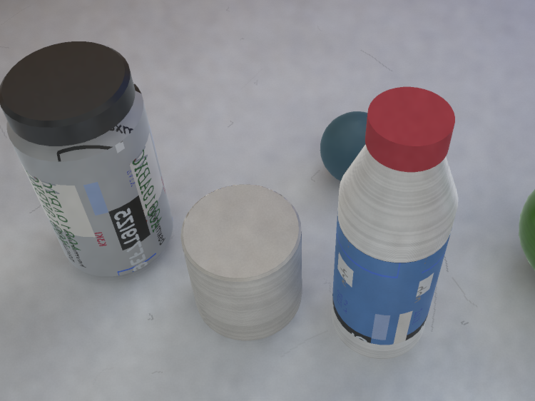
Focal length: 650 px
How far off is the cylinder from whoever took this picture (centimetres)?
28.8 cm.
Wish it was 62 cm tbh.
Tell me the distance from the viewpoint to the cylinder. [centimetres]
28.8 cm.
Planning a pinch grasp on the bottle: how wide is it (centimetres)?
4.4 cm.
